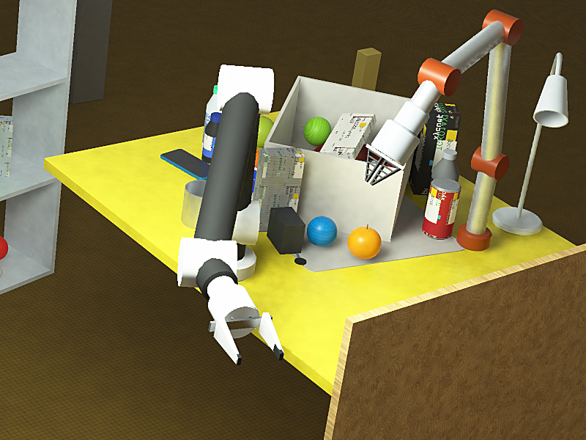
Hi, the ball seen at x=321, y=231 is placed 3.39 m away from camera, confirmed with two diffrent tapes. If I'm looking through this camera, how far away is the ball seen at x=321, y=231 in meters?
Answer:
3.39 m
